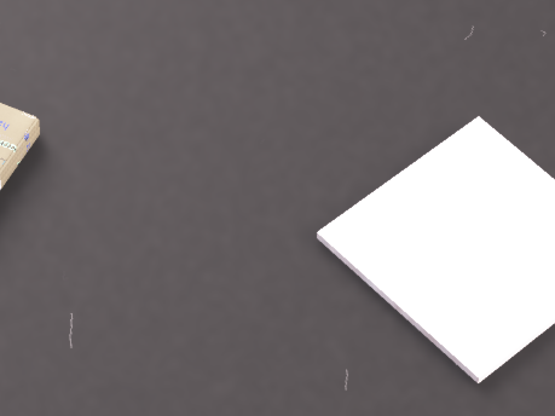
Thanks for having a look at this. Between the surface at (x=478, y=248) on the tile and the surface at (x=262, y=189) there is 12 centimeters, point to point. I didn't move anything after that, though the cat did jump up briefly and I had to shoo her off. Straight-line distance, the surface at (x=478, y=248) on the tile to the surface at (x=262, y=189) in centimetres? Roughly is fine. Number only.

12

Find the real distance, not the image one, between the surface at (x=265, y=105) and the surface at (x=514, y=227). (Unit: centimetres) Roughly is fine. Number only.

16

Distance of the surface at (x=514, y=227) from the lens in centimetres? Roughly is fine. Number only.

122

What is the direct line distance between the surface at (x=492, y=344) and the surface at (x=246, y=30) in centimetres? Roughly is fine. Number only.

25

